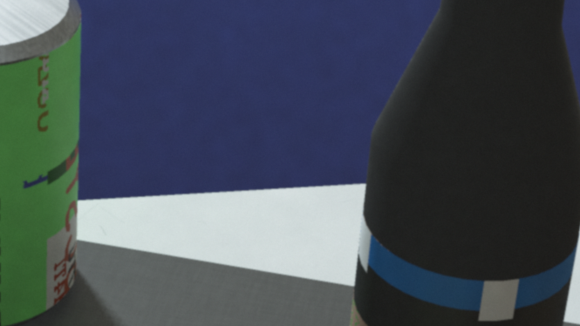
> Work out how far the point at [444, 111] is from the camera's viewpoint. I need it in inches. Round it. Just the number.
19
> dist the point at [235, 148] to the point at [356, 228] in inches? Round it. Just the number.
15
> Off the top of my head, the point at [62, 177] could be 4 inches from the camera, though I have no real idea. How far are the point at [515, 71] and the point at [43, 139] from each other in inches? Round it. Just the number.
8
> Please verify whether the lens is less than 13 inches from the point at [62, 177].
no
